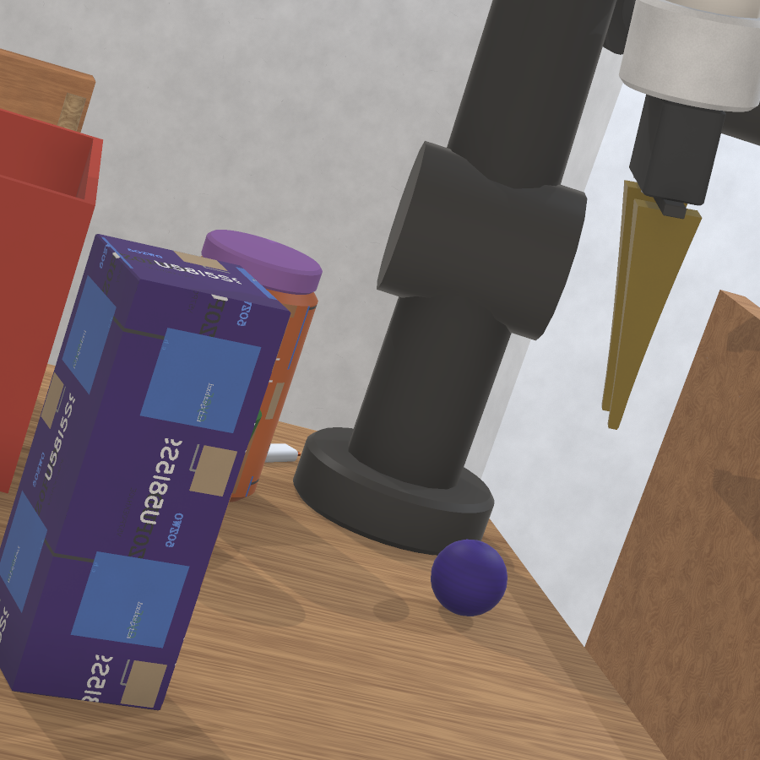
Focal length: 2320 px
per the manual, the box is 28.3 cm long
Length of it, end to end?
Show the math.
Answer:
Real span = 28.3 cm (as stated)
There's nothing to calculate: the length is 28.3 cm.
